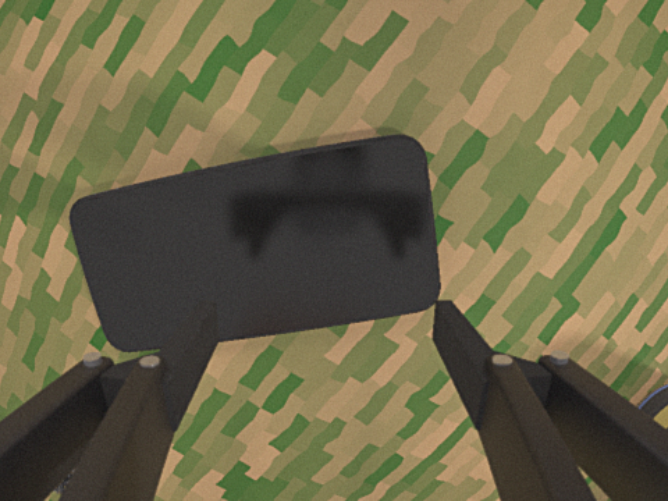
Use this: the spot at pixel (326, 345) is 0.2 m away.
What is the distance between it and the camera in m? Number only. 0.2
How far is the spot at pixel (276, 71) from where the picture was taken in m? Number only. 0.167
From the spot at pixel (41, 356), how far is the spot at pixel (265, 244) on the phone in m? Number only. 0.145
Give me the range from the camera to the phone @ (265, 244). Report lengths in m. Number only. 0.178
